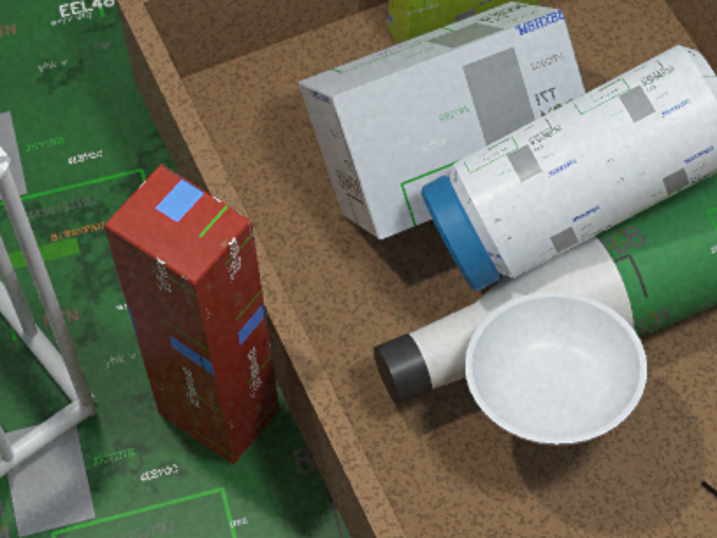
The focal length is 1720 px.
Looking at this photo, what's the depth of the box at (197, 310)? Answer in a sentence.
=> Its depth is about 697 mm.
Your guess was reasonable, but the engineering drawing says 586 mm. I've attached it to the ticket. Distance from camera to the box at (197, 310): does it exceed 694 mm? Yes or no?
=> no
